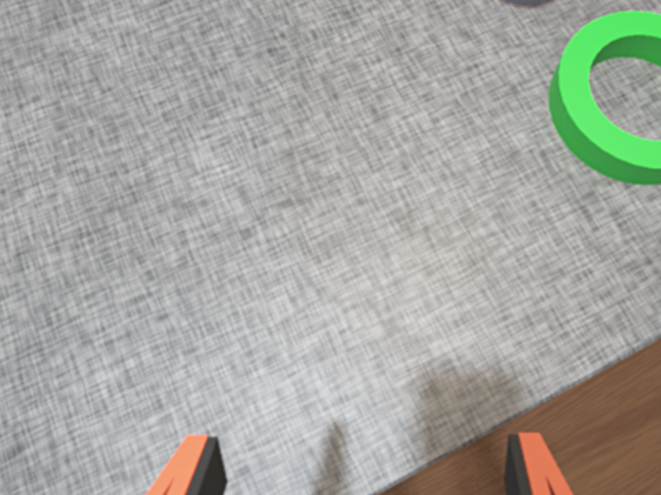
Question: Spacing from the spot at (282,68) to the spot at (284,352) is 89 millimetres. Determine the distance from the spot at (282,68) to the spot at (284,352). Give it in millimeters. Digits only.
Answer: 89

